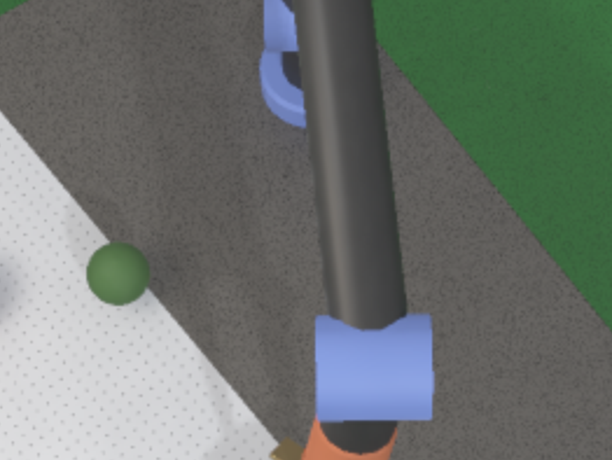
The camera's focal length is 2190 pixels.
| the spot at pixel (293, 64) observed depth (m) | 1.98 |
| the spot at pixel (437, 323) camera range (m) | 1.94 |
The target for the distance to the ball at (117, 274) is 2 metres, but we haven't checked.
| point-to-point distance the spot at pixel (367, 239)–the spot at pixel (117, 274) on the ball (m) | 0.43 |
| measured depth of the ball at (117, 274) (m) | 1.91 |
